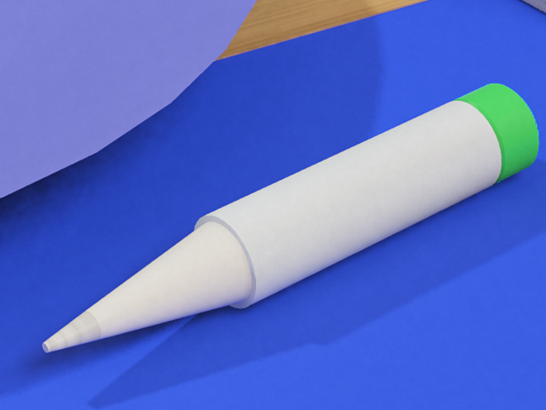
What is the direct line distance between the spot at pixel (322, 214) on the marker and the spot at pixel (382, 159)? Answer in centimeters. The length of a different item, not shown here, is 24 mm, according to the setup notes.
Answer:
1.8
